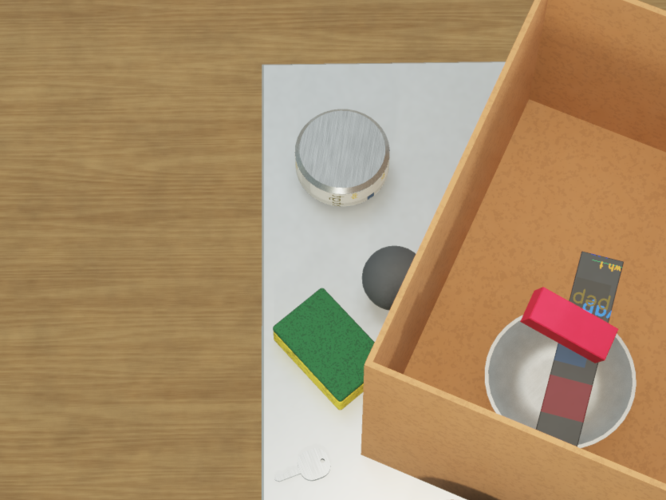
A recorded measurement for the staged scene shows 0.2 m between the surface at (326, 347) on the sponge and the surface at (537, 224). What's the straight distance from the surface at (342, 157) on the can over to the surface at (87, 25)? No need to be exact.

0.9 m

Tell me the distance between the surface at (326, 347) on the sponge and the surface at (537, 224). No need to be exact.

0.2 m

